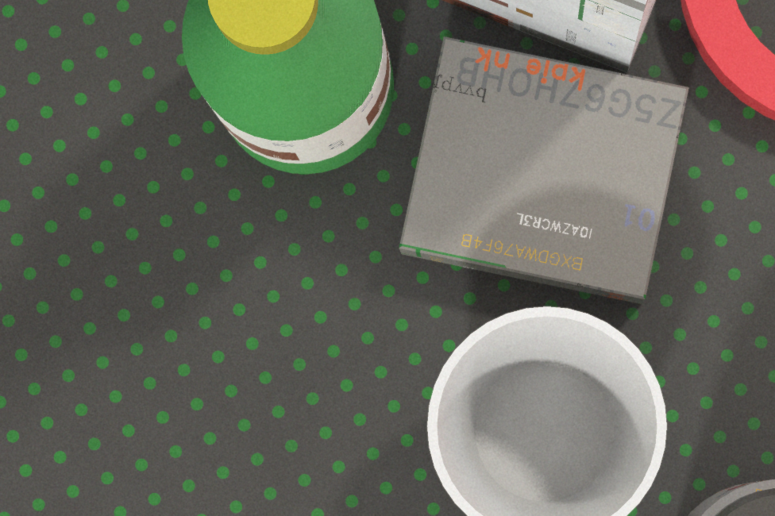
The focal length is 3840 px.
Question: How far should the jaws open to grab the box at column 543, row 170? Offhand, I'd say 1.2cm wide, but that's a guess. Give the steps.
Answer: Depth ≈ 126.5 cm
Edge pixels: (421, 145), (666, 196)
Size in pixels = √((666 - 421)² + (196 - 145)²) = 250 px
True size = depth · size in pixels / focal length = 126.5 · 250 / 3840 = 8.2 cm
